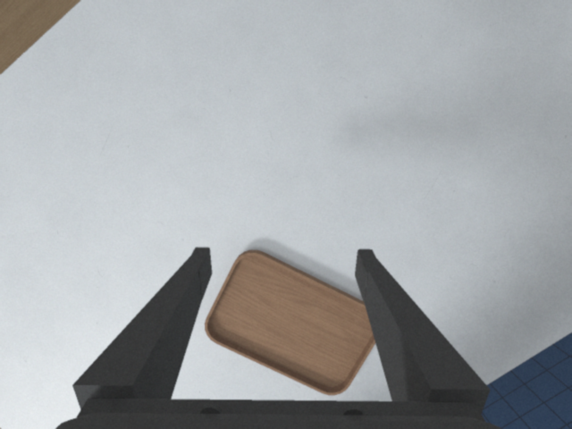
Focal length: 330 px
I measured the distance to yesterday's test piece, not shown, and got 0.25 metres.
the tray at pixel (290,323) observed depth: 0.428 metres.
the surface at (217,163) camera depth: 0.398 metres.
